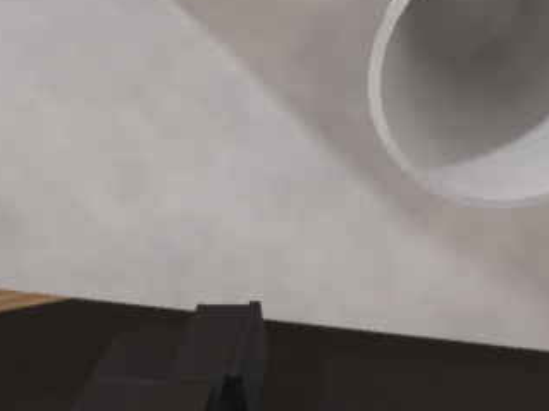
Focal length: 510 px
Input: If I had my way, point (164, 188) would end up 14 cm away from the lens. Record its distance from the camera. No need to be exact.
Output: 29 cm
